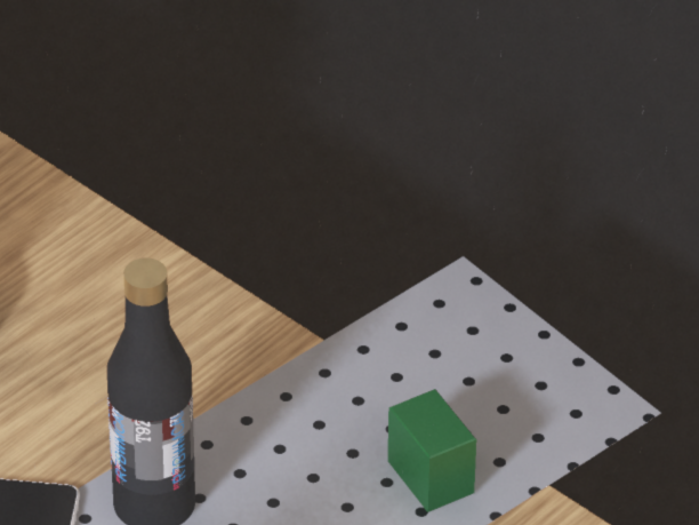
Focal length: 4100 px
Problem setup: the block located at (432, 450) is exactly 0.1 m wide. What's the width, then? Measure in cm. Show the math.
True size = 10.0 cm (as stated)
No estimate is needed, so the answer is 10.0 cm.
